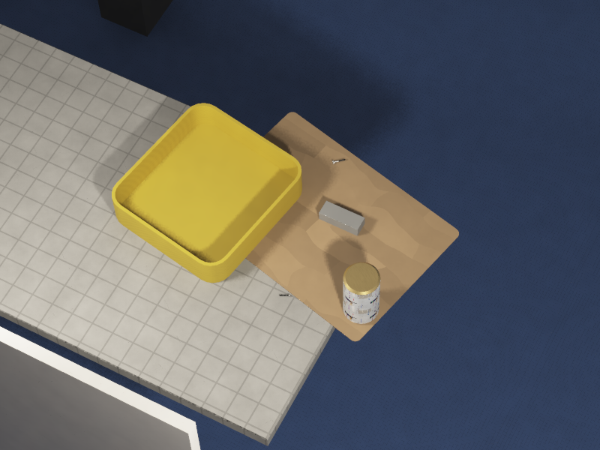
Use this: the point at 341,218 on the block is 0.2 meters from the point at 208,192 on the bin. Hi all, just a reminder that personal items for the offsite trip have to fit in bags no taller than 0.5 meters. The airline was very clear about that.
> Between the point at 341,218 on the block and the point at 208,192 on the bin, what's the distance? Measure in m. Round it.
0.2
